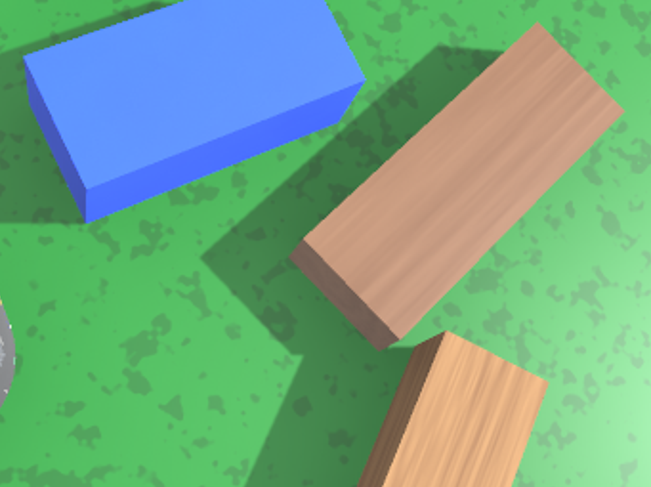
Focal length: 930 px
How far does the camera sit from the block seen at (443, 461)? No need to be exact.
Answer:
It's about 25 cm away.
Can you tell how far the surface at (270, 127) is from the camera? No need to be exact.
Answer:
It's about 27 cm away.
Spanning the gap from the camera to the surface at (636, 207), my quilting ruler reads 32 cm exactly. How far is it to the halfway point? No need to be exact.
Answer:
That would be 16 cm.
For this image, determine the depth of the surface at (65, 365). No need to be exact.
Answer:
That's 26 cm.
